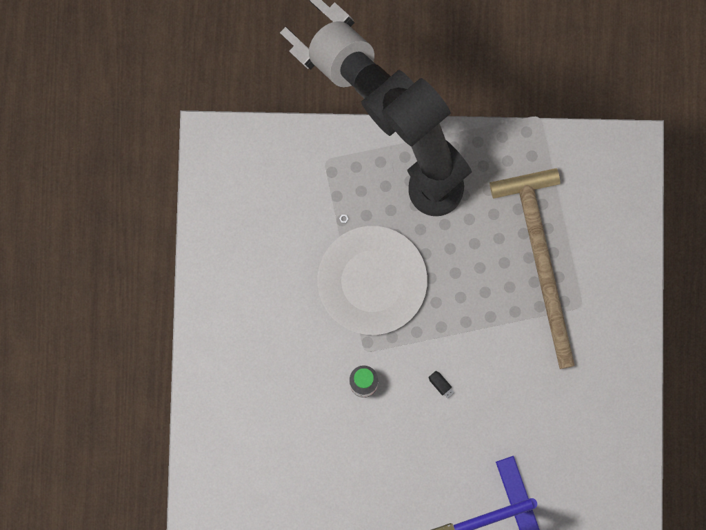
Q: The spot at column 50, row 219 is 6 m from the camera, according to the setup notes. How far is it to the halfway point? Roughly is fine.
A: That would be 3 m.
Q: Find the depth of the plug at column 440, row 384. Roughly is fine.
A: That's 4.8 m.
